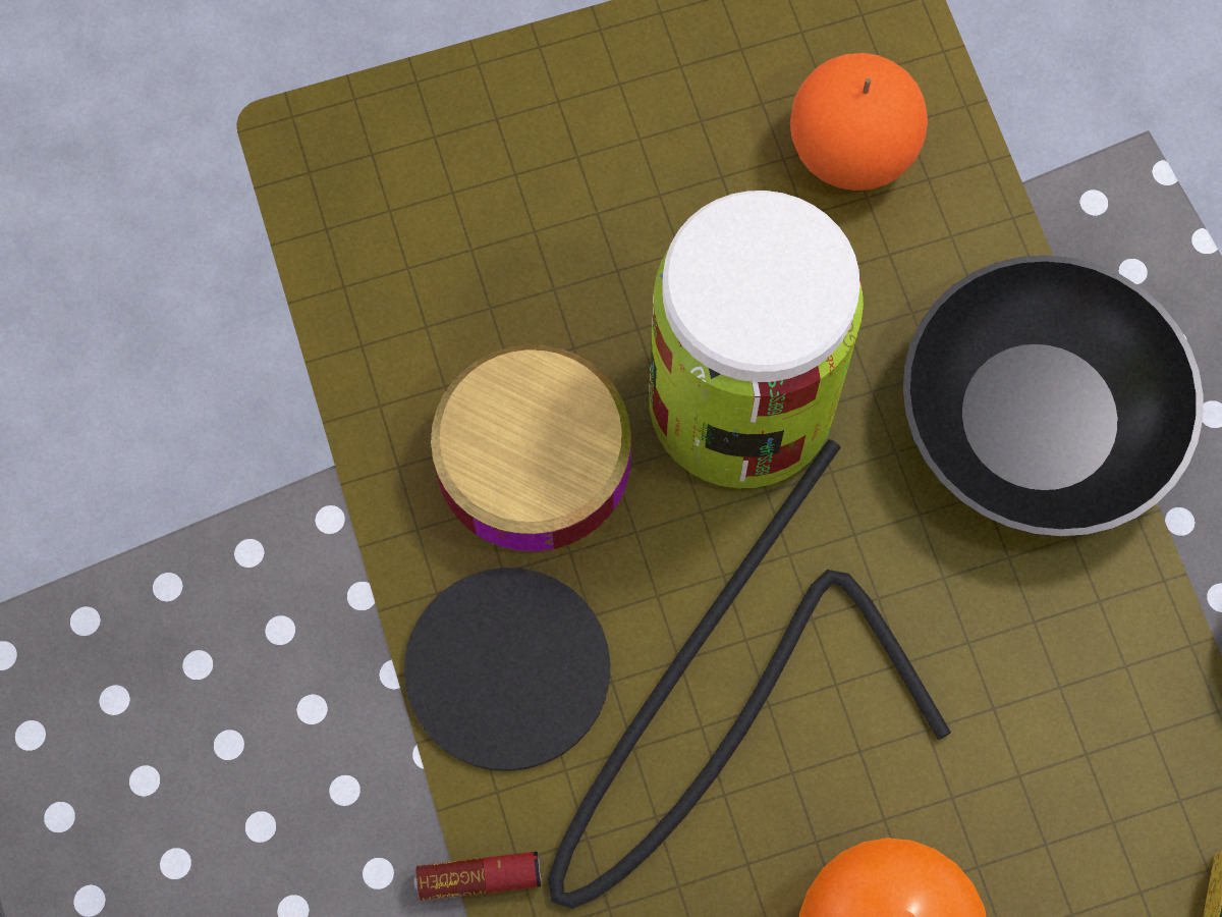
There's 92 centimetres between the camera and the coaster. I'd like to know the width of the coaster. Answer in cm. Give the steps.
Depth: about 92.0 cm (as stated)
Edges: (404, 669), (609, 669)
Size in pixels = 609 - 404 = 205 px
Focal length: about 2150 px
True size = depth * size in pixels / focal length = 92.0 * 205 / 2150 = 8.8 cm
